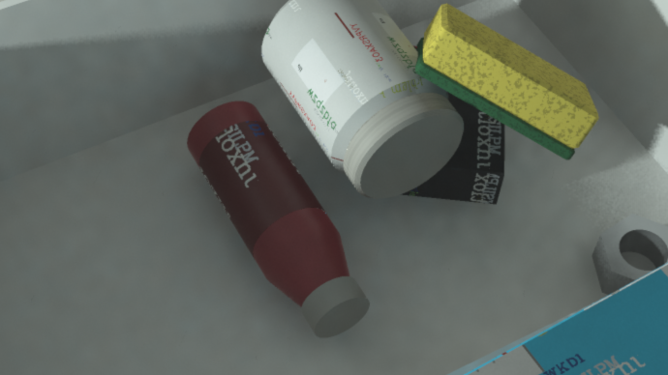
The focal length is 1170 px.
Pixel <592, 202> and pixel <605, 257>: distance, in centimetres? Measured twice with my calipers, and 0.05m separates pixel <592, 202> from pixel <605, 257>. 5 cm
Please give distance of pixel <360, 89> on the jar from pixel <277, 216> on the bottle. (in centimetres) approx. 7.3 cm
